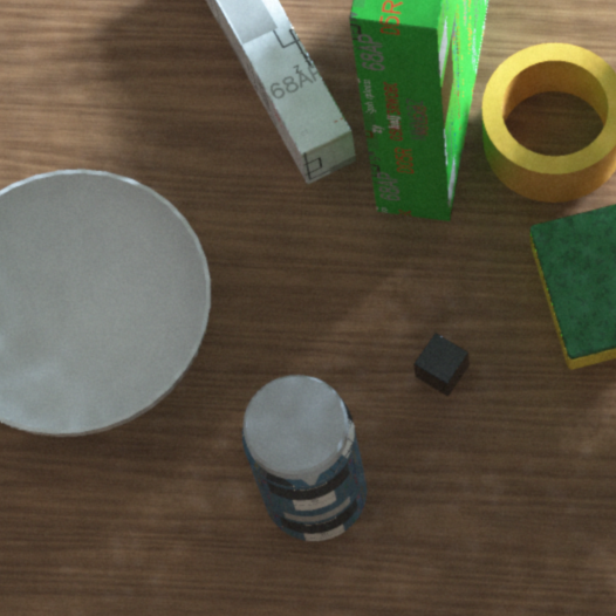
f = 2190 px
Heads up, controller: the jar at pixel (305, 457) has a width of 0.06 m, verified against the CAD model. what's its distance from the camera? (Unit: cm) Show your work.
True size = 6.0 cm, as given
Endpoints: (252, 471), (357, 445)
Size in pixels = sqrt((357 - 252)**2 + (471 - 445)**2) = 108 px
Depth = focal length * true size / size in pixels = 2190 * 6.0 / 108 = 121.7 cm
